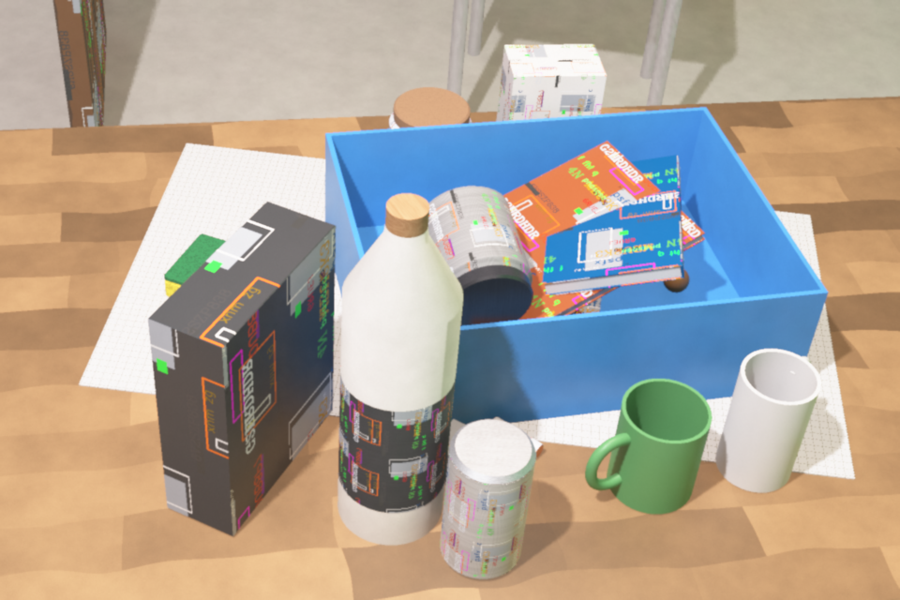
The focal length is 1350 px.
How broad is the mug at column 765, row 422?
2.6 in.

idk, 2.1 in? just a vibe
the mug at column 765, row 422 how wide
2.6 in.

